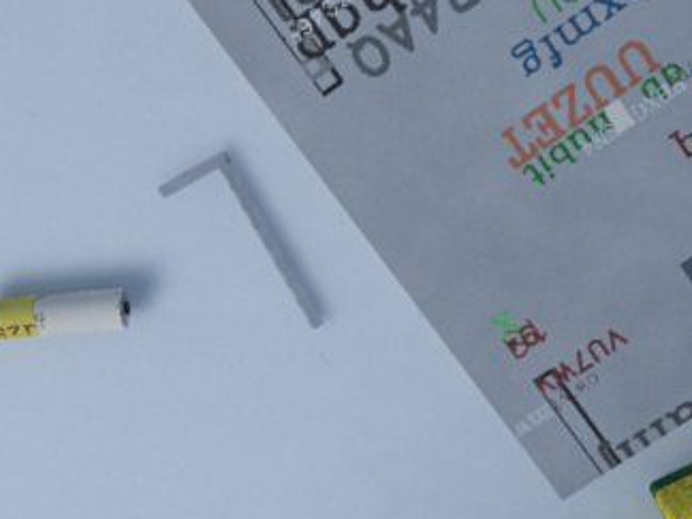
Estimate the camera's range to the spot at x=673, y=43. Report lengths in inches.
Estimated at 12.7 in.
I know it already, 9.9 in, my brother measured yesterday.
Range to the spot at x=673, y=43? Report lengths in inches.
Depth: 9.9 in.
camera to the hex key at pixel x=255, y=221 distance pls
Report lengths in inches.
10.6 in from the camera.
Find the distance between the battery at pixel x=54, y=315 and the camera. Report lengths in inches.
Depth: 10.5 in.
